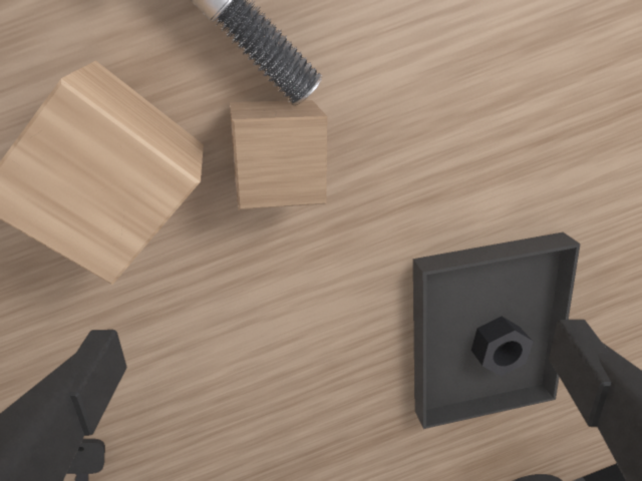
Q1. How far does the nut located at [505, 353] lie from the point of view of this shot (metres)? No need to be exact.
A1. 0.34 m

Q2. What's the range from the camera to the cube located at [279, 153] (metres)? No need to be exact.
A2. 0.22 m

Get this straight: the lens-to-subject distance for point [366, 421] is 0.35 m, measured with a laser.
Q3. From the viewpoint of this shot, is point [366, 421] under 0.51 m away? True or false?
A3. True

